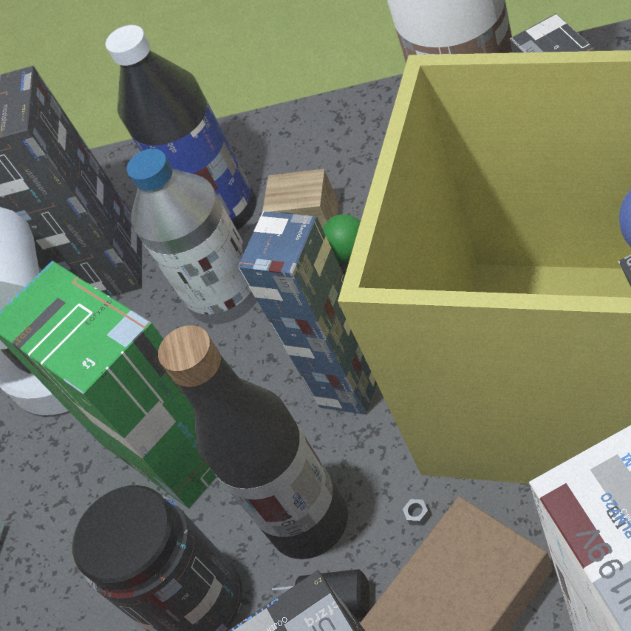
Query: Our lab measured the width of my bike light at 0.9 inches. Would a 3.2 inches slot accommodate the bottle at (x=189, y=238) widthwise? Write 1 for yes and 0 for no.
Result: 1
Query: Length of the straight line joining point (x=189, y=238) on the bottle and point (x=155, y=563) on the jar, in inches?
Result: 10.5
